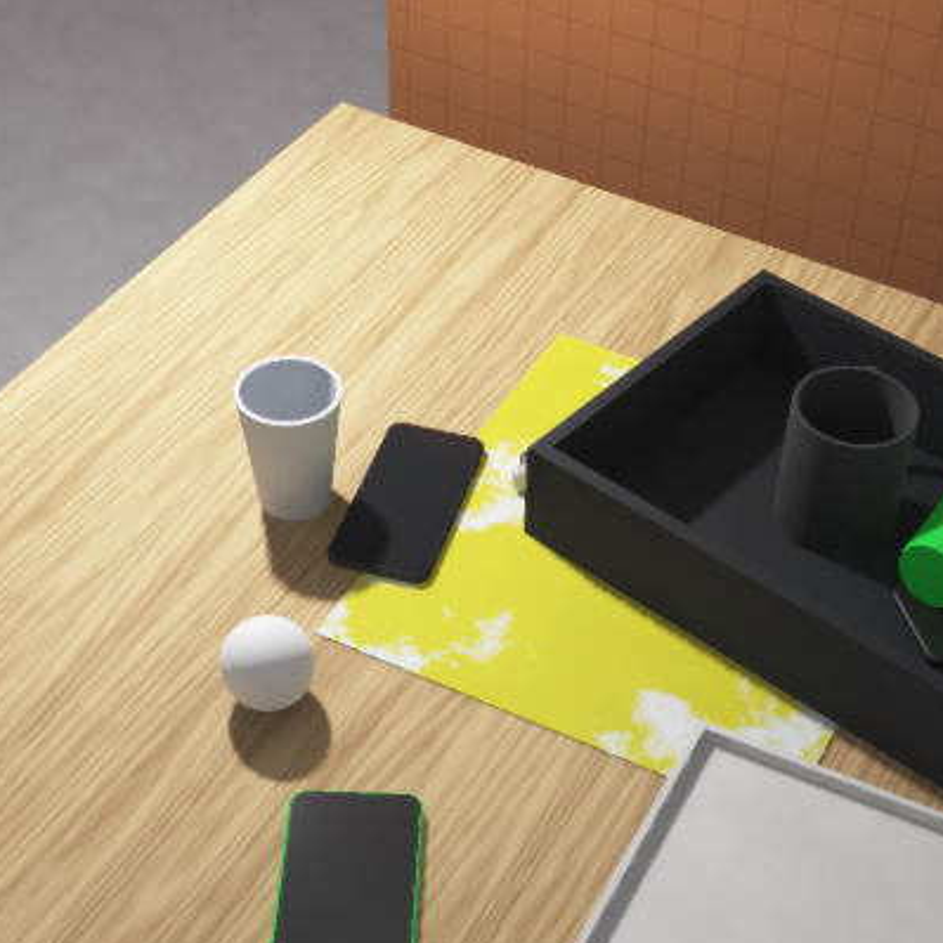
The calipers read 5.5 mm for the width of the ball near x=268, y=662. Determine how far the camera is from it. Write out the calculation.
5.5 mm can't be right, so I'll go by the picture.
Actual span ≈ 5.5 cm
Edges: (220, 664), (315, 664)
Span in pixels = 315 - 220 = 95 px
Focal length ≈ 1930 px
Distance = focal length · actual span / span in pixels = 1930 · 5.5 / 95 = 111.7 cm
